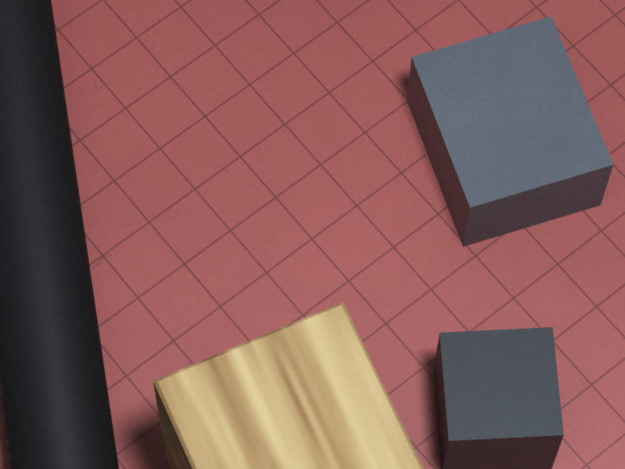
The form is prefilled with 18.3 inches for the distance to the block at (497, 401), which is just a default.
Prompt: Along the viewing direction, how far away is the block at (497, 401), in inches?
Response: 20.5 inches.

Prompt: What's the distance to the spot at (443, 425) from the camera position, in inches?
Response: I'd say 20.9 inches.

